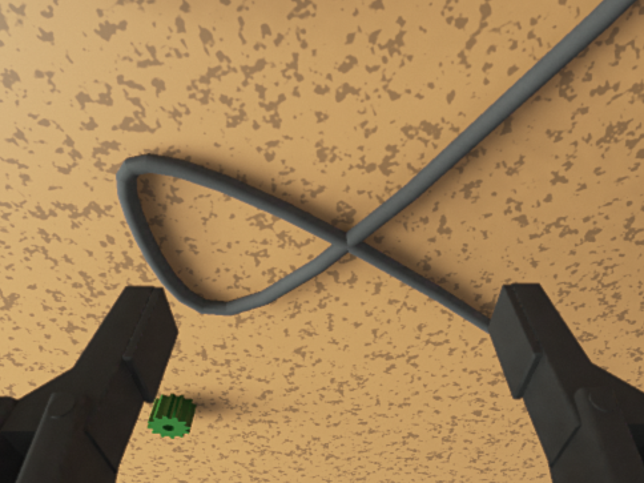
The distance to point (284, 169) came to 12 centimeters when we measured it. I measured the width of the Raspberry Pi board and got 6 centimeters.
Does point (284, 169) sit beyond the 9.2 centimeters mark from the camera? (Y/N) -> Y
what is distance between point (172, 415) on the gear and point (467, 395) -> ~12.6 centimeters
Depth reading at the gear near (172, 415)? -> ~18 centimeters
